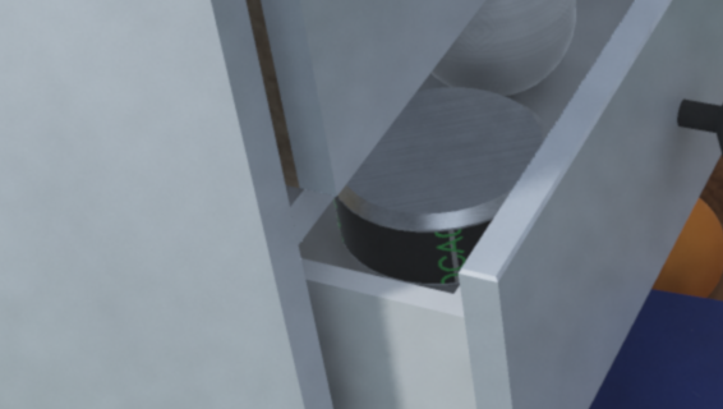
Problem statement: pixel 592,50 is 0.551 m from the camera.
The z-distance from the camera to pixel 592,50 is 0.551 m.
